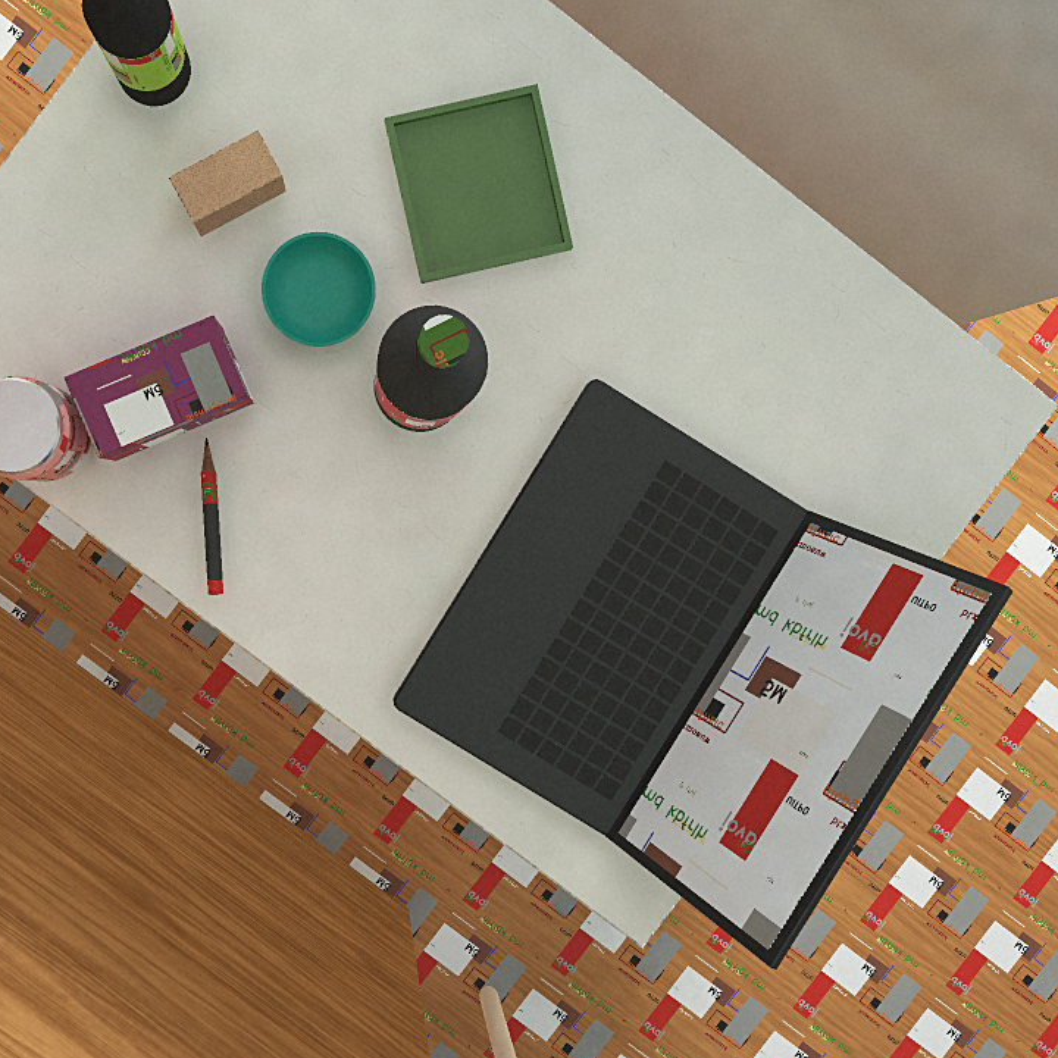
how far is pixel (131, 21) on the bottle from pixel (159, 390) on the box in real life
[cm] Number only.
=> 26
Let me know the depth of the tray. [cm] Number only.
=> 109
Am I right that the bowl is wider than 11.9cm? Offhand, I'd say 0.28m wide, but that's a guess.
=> nope
